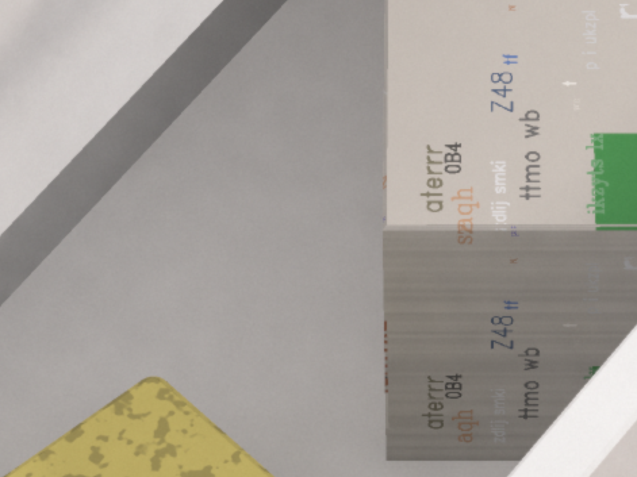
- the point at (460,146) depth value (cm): 126
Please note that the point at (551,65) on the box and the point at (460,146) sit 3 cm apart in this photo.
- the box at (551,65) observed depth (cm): 135
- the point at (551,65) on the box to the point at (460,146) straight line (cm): 3
